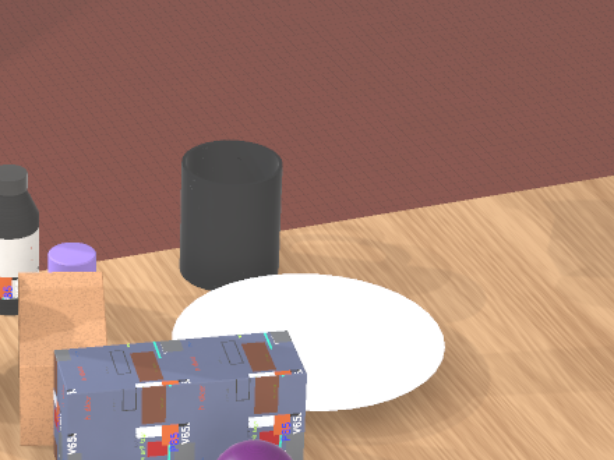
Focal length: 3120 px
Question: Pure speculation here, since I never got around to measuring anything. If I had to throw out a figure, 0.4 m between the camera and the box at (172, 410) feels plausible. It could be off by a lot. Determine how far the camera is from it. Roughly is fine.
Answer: Relative to the camera, the box at (172, 410) sits at a depth of 2.3 m.

